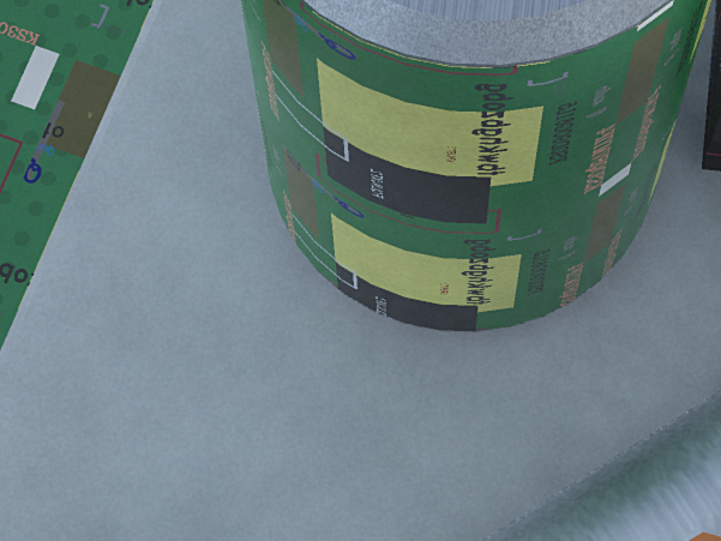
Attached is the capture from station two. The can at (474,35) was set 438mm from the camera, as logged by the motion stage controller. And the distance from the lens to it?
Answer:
438mm
